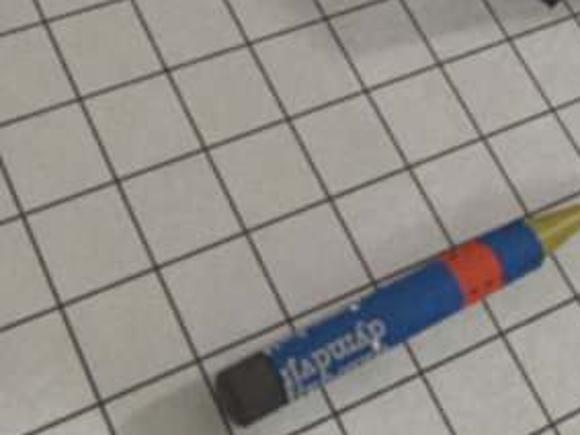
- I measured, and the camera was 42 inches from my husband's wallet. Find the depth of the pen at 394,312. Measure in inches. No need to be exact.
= 8
